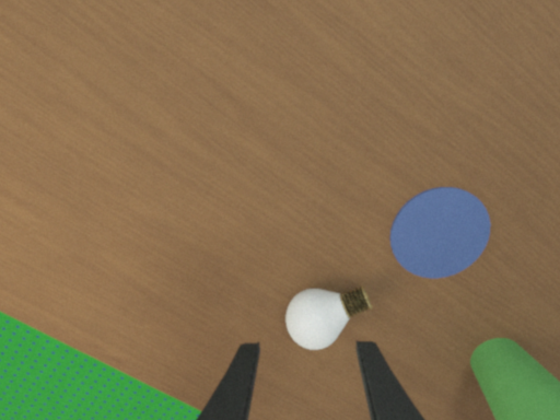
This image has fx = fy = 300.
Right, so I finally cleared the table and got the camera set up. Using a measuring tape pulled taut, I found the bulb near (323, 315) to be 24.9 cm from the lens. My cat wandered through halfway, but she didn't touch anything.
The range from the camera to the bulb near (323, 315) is 24.9 cm.
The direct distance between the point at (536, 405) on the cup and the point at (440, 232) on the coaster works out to 14.6 cm.
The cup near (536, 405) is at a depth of 22.9 cm.
